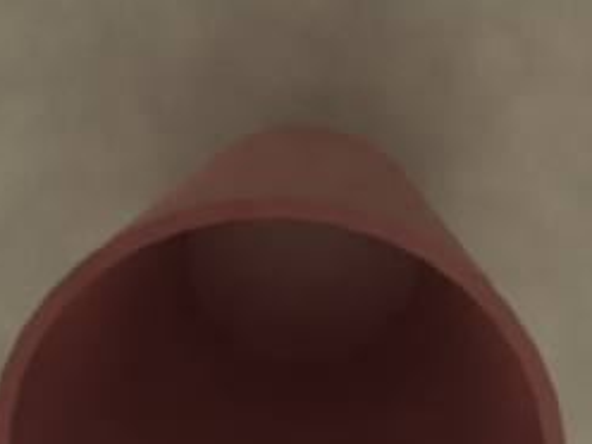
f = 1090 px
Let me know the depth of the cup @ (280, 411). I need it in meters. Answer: 0.244
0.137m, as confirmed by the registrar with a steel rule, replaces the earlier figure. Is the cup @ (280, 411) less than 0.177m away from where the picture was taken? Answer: Yes.
